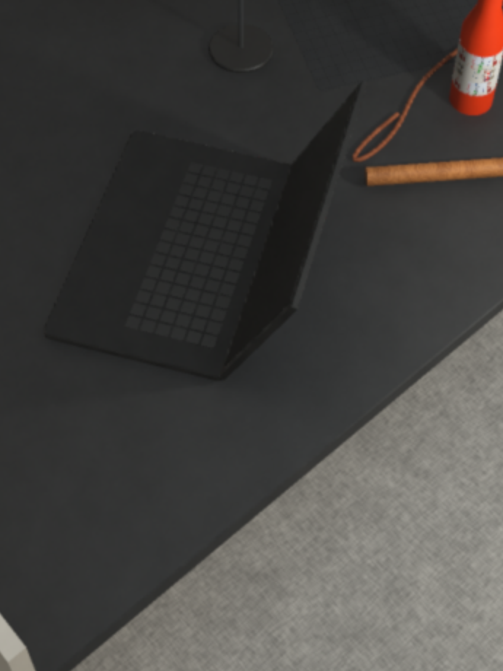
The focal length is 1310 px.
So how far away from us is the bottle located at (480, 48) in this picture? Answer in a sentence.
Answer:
The camera is separated from the bottle located at (480, 48) by 5.5 ft.
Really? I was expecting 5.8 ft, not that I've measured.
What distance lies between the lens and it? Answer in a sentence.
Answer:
Measured from the camera, the bottle located at (480, 48) is 5.5 ft away.
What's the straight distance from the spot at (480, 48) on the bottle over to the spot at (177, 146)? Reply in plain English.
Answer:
Straight-line distance, the spot at (480, 48) on the bottle to the spot at (177, 146): 1.4 ft.
